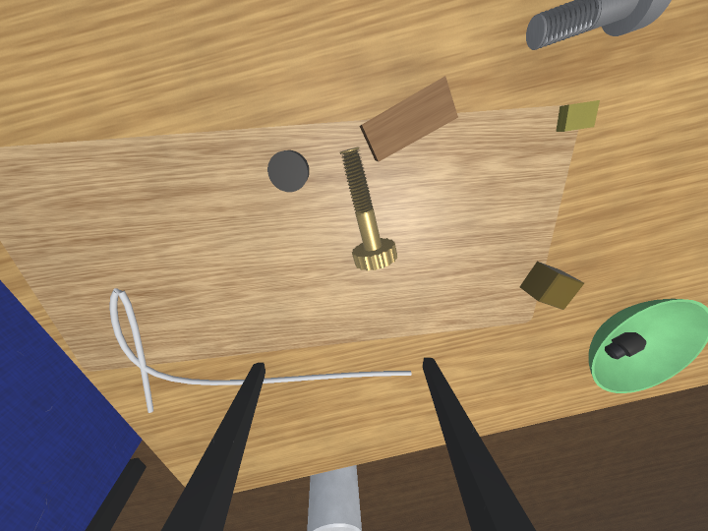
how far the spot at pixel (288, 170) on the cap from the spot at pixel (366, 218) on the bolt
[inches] 2.7
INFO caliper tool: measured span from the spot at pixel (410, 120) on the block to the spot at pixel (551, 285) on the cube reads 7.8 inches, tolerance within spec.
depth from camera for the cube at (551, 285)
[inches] 10
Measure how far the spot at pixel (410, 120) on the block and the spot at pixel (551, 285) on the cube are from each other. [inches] 7.8
